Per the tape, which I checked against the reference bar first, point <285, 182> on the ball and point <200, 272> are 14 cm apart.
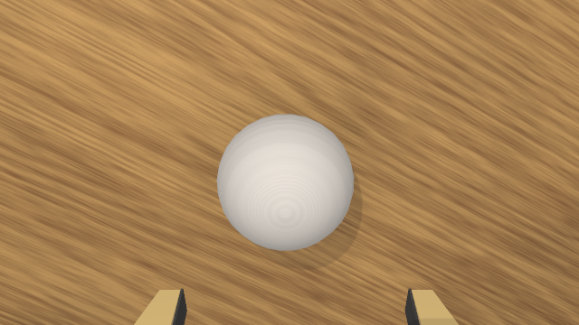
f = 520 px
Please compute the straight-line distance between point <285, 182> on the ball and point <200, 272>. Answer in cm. I'll go with the given 14 cm.
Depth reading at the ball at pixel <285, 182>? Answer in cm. The depth is 25.9 cm.
